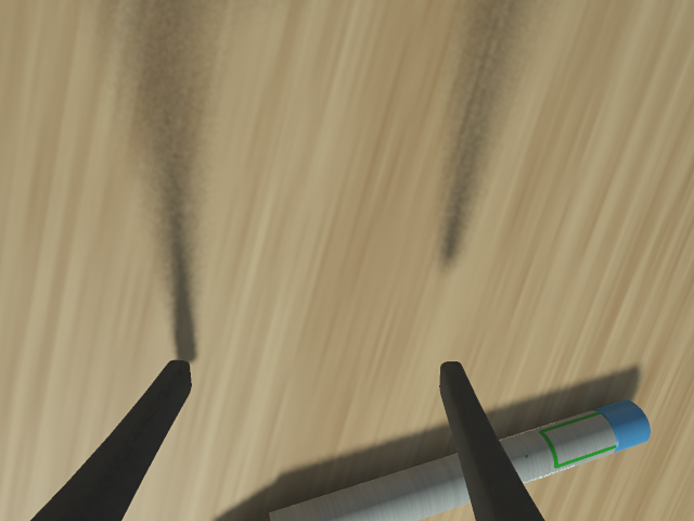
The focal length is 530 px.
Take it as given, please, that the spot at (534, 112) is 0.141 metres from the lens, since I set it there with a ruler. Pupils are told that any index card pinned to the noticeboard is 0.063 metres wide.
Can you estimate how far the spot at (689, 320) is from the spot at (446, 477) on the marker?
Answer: Straight line: 0.099 metres.
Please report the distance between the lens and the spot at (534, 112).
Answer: The stated value is 0.141 metres.
